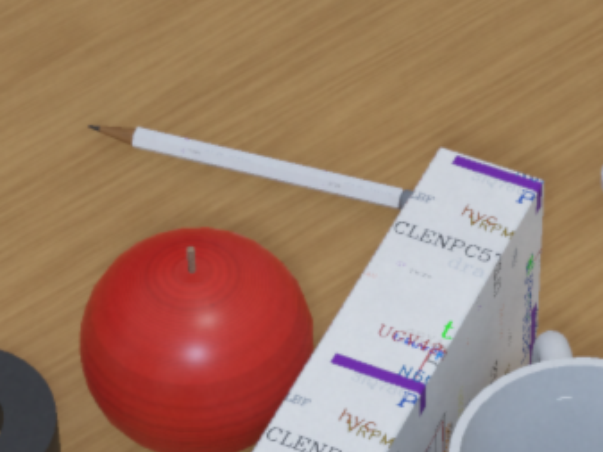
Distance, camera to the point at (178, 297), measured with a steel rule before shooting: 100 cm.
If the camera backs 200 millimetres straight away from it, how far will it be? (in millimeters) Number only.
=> 1200
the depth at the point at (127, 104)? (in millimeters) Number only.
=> 1157
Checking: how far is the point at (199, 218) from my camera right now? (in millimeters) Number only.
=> 1118
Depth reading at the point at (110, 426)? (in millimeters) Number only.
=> 1054
